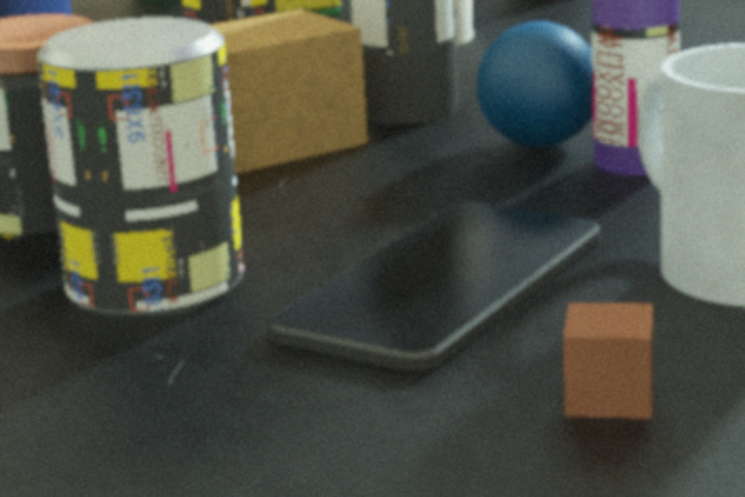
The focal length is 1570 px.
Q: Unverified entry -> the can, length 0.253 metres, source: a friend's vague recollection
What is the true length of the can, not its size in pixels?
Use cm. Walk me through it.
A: Distance ≈ 64.3 cm
Edges: (128, 19), (153, 317)
Size in the image = √((153 - 128)² + (317 - 19)²) = 299 px
True size = distance × size in the image / focal length = 64.3 × 299 / 1570 = 12.2 cm
